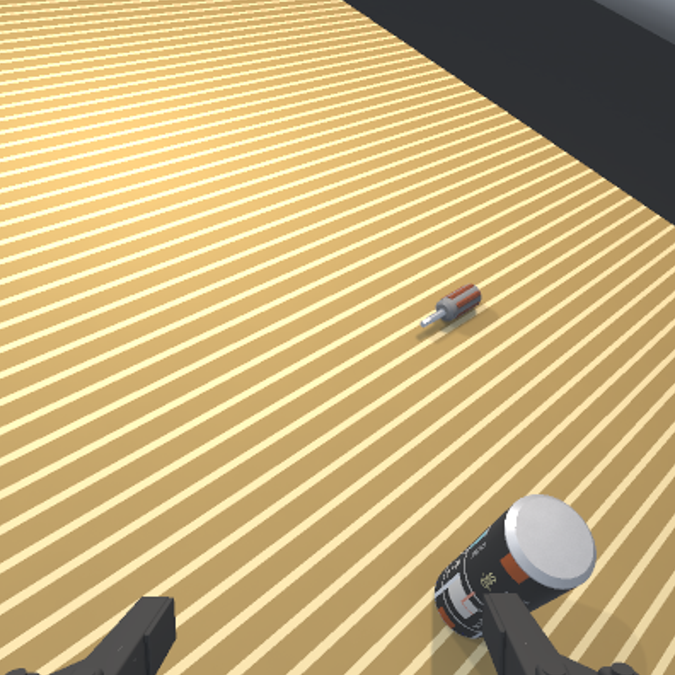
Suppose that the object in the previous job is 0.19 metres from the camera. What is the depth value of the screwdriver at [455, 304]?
0.552 metres.
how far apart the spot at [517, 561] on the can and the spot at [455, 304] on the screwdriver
0.319 metres.
